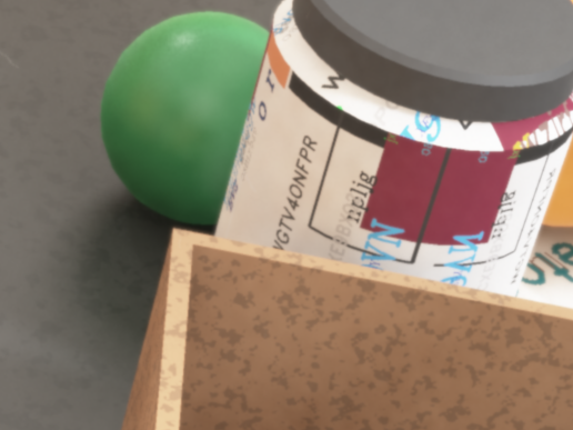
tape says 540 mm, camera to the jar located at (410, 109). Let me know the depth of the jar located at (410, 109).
540 mm

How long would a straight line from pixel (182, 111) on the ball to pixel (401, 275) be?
97 mm

